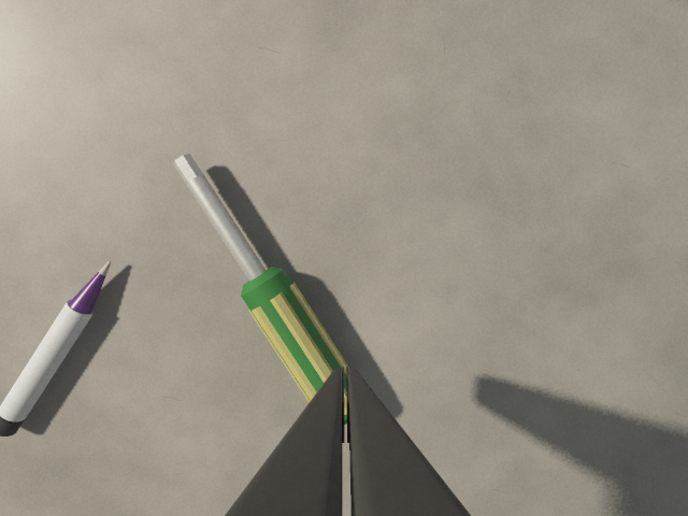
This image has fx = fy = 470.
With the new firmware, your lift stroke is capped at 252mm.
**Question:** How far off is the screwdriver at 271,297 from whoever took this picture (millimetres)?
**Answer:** 181

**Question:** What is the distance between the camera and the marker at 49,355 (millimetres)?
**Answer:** 192

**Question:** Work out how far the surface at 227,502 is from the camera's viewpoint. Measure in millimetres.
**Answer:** 213

